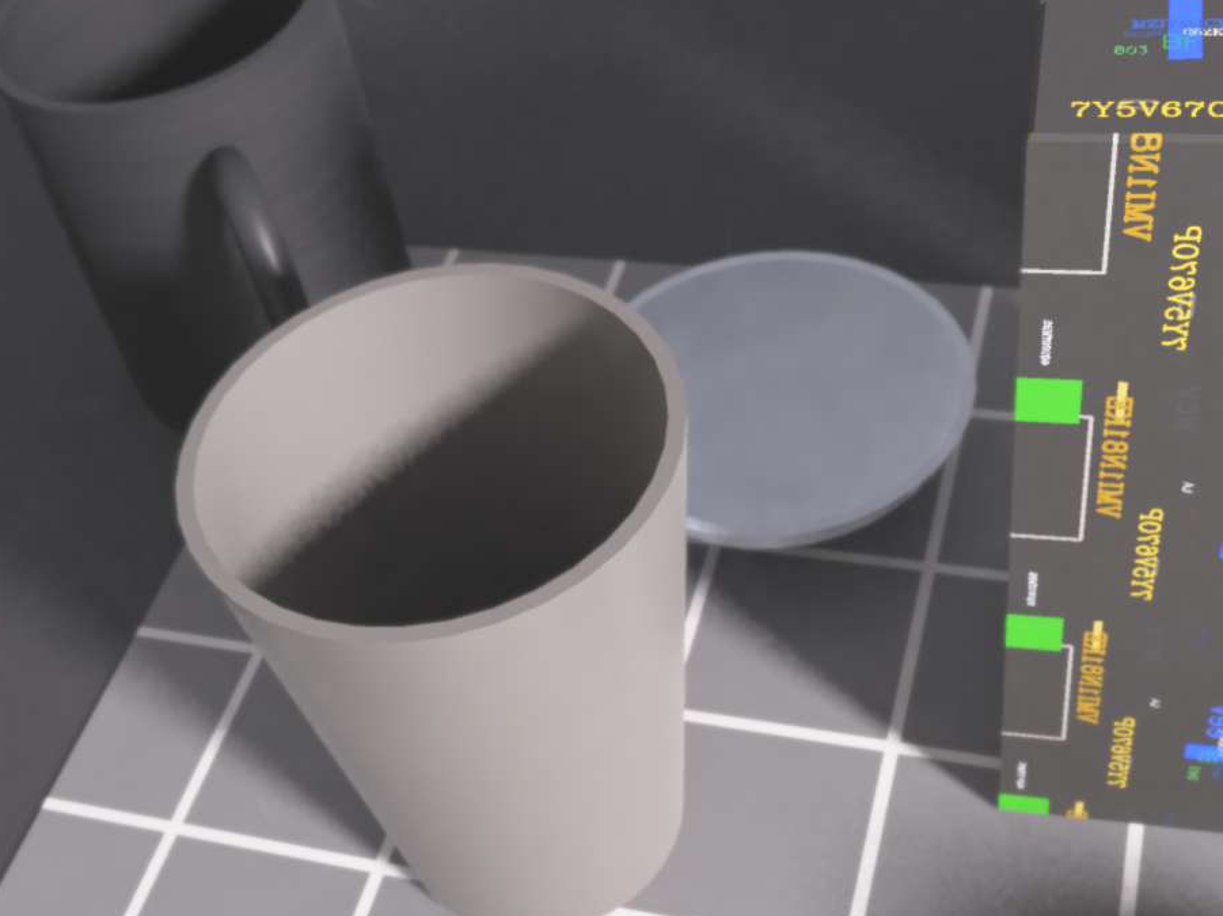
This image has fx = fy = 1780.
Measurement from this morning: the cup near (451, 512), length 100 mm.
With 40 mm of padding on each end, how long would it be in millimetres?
180 mm
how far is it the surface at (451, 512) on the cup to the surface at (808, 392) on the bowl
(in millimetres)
98 mm
